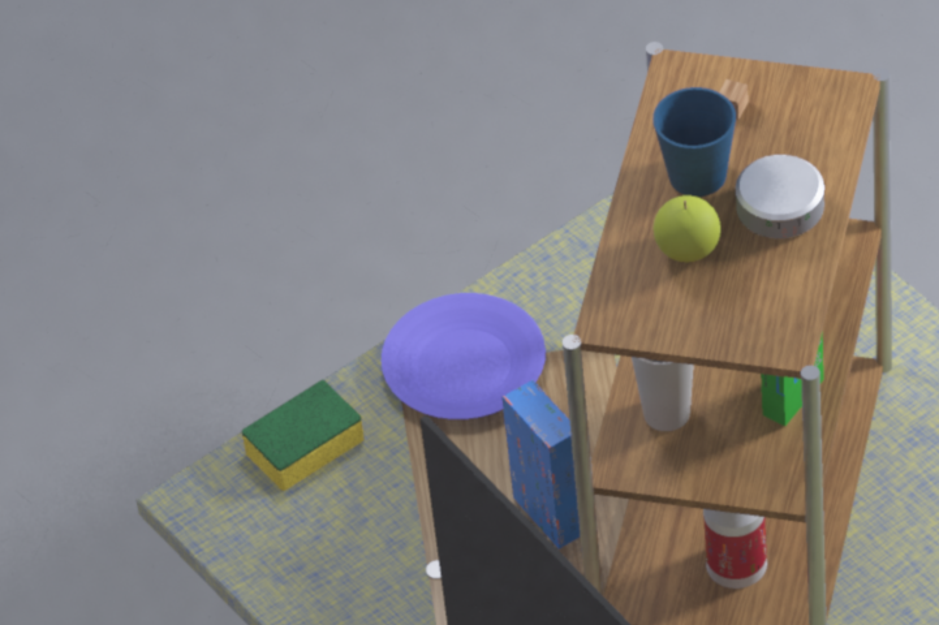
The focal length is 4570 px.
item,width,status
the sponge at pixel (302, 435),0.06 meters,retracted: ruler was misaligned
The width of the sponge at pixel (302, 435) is 0.08 meters.
